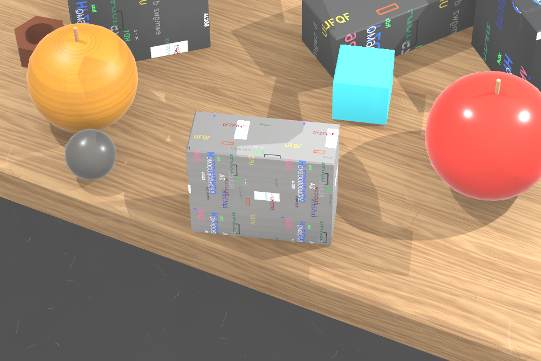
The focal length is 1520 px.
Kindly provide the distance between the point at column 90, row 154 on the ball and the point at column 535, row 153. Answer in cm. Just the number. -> 26.3
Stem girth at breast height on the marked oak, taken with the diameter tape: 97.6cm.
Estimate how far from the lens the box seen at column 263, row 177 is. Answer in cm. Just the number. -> 86.1
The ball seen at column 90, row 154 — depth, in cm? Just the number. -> 91.2
